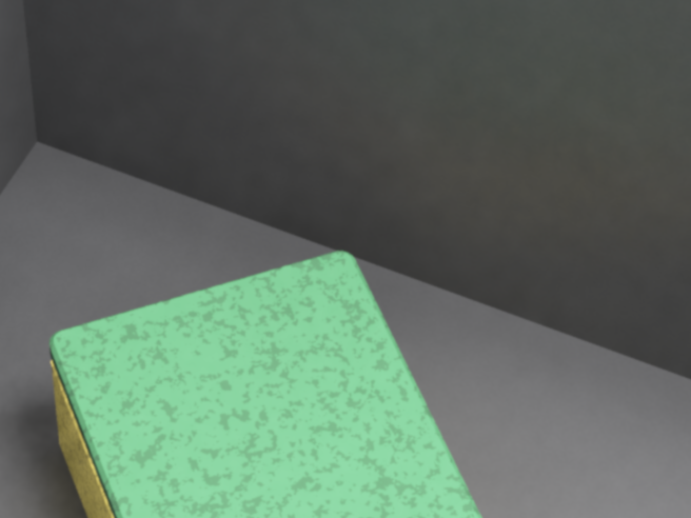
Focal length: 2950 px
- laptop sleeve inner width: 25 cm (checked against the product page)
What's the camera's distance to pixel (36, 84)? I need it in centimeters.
72 cm, roughly.
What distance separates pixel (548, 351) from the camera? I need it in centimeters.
About 69.9 cm from the camera.
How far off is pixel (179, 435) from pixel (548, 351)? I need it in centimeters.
About 10.8 cm, straight-line.
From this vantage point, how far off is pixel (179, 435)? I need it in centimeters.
Pixel (179, 435) sits about 63.2 cm away.
